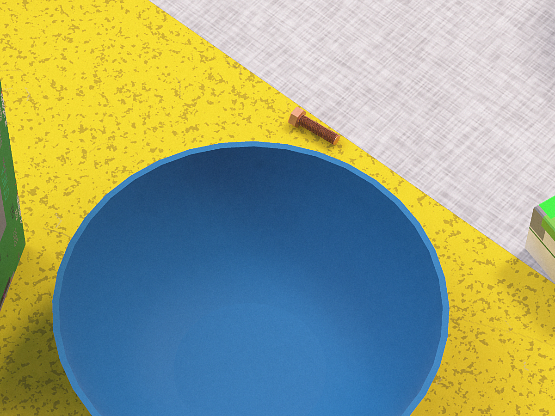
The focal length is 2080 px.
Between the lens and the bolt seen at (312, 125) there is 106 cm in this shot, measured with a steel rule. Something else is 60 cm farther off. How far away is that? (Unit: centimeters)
166 cm

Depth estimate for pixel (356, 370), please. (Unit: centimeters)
98 cm

